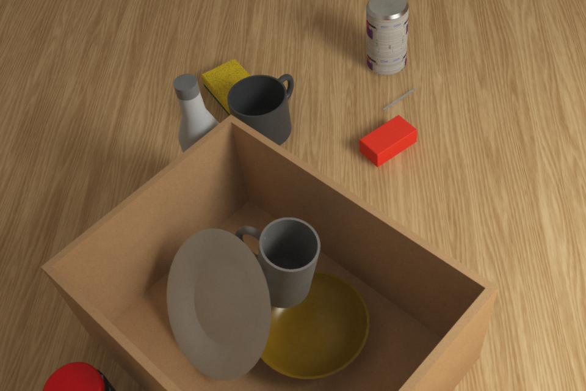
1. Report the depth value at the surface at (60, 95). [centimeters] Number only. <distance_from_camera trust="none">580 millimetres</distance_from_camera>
121.4
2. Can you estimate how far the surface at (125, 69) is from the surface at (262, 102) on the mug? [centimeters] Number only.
28
